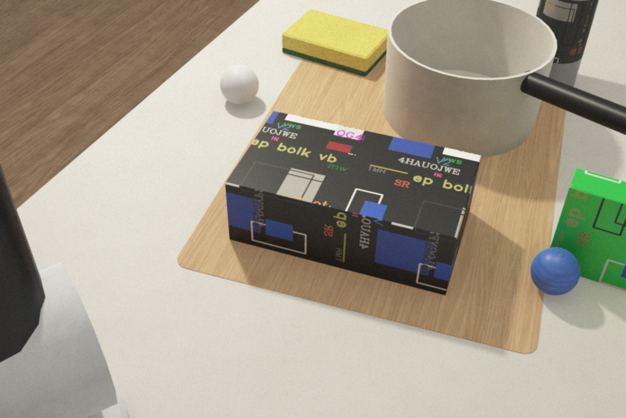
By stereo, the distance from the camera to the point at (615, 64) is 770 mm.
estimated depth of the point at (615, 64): 770 mm
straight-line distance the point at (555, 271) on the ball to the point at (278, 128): 228 mm
